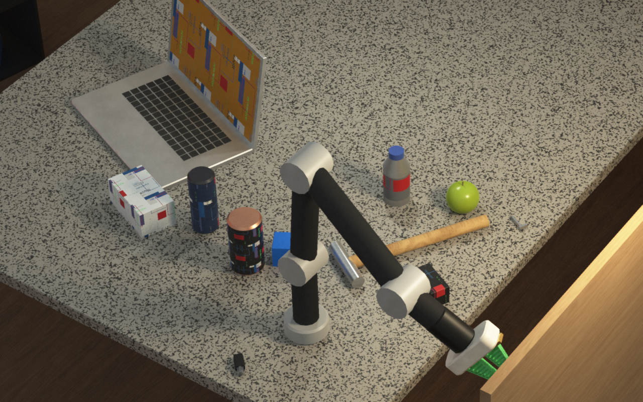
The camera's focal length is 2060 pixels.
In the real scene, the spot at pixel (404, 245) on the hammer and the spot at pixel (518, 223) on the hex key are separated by 0.23 m, point to point.
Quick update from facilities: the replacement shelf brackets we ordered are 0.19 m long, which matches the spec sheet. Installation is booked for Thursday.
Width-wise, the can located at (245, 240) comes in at 0.06 m.
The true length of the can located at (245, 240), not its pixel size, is 0.13 m.
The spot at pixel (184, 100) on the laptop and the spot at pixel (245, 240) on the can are 0.55 m apart.
